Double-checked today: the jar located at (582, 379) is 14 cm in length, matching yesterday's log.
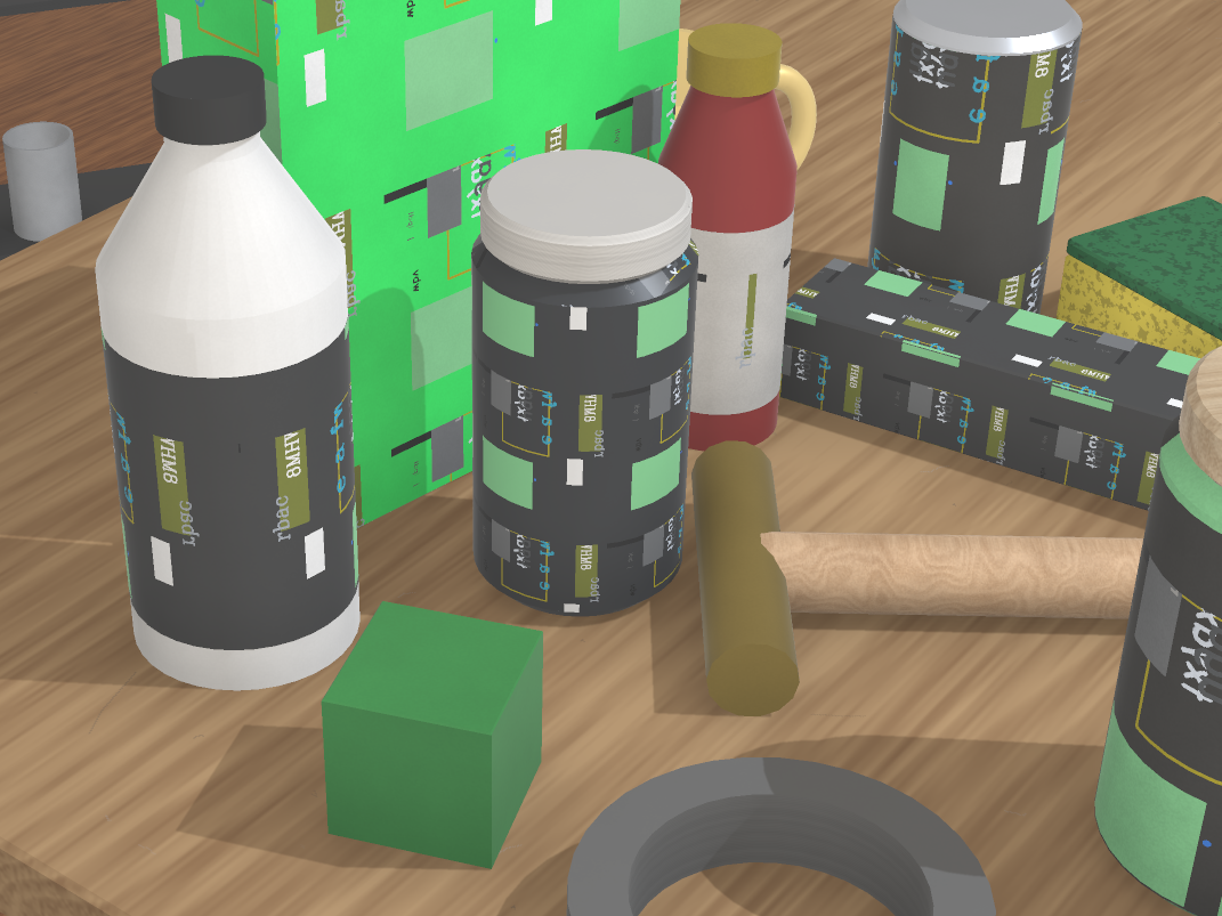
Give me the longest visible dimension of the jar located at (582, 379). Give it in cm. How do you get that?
Real span = 14.0 cm, as given
Answer: 14.0 cm
